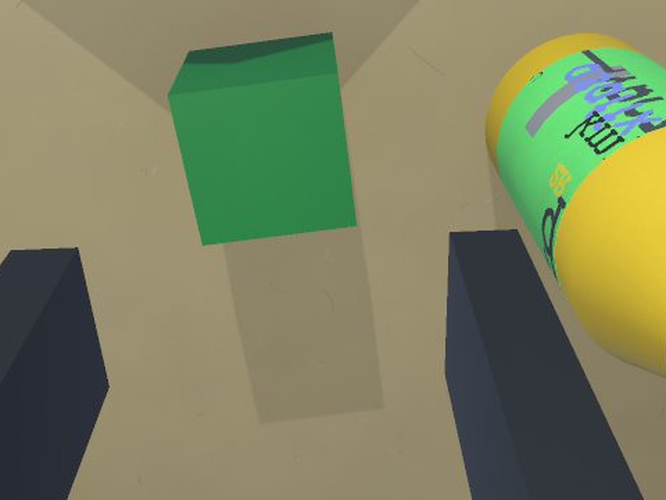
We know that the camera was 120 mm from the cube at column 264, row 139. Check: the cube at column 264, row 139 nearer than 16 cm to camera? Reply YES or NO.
YES
